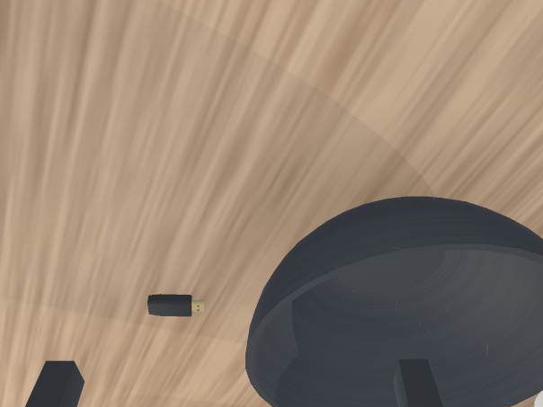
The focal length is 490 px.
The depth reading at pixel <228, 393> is 34.2 cm.
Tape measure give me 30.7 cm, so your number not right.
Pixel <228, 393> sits 30.7 cm from the camera.
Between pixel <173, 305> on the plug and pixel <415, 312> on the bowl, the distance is 11.7 cm.
